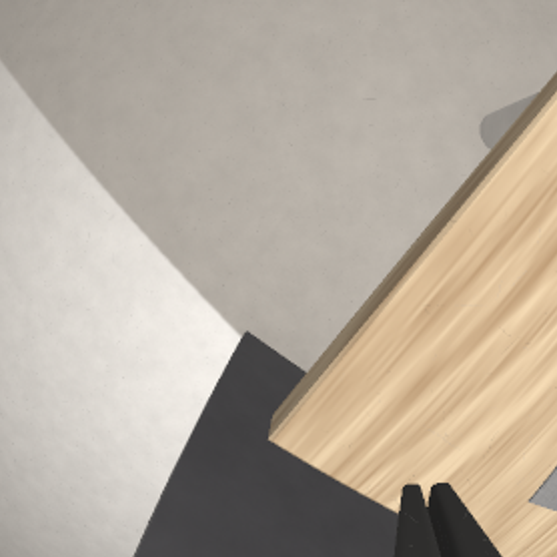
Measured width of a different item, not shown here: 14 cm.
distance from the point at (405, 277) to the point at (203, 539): 32.9 cm
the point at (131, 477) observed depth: 99.3 cm
